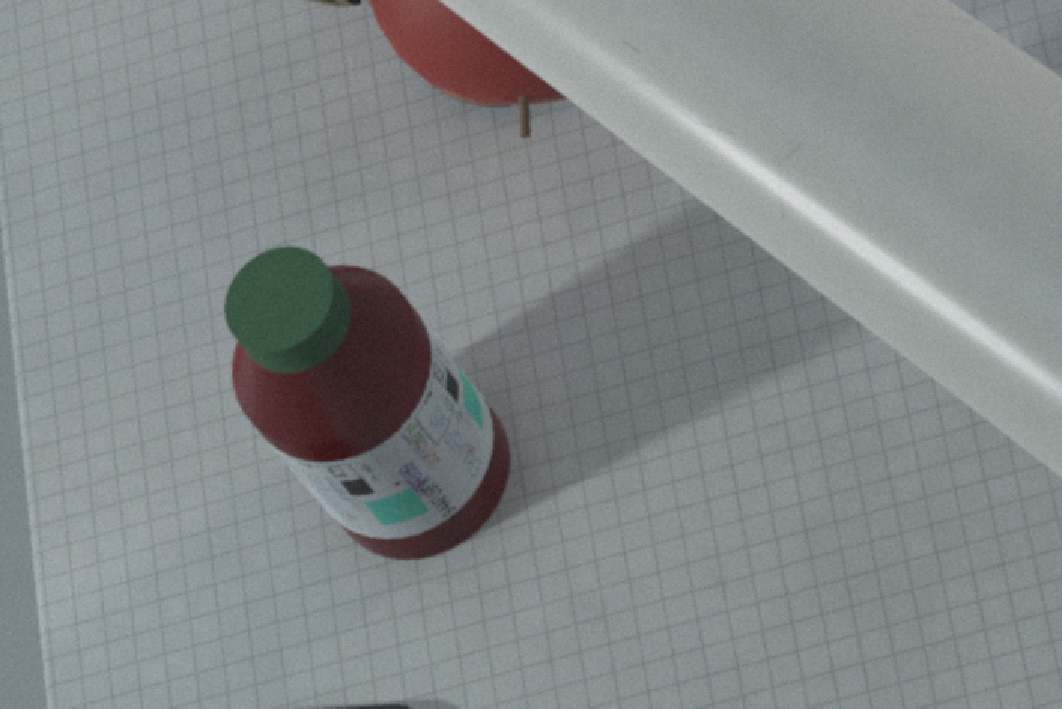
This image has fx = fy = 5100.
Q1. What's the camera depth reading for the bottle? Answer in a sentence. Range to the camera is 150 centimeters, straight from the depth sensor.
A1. Measured from the camera, the bottle is 150 centimeters away.

